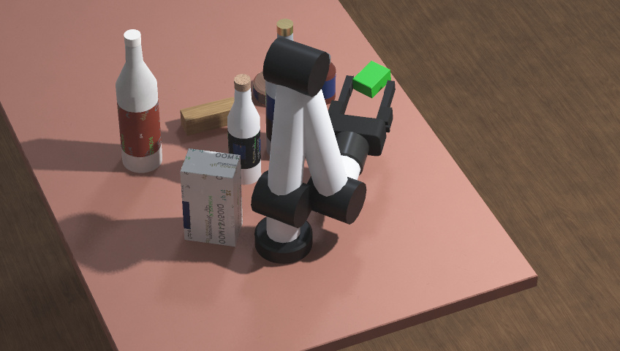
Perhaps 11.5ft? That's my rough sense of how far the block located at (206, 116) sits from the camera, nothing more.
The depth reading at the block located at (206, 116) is 11.7ft.
